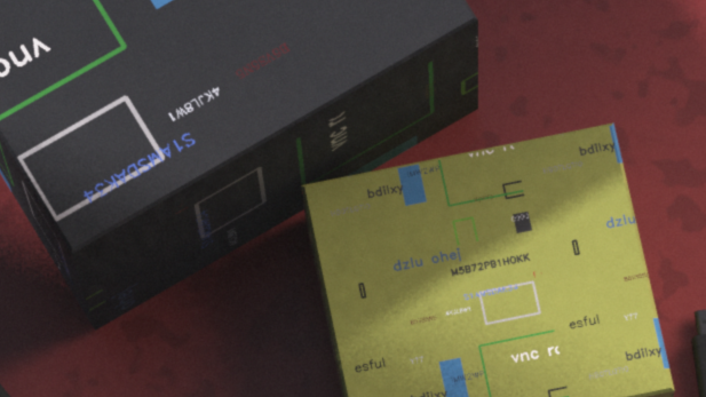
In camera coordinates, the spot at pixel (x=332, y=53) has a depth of 45.9 in.
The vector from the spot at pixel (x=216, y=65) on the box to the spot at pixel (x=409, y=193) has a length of 2.7 in.
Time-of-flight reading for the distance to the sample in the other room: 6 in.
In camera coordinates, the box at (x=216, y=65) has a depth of 45.9 in.
